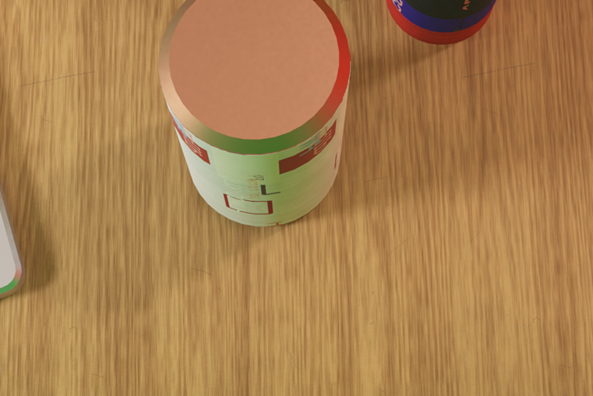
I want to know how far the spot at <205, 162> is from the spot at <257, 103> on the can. Just about 0.042m.
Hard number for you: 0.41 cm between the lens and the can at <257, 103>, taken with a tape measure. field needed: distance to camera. It looks closer to 0.413m, so I'd double-check that 0.41 cm.
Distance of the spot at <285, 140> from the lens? Depth: 0.412m.
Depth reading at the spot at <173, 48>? Its depth is about 0.418m.
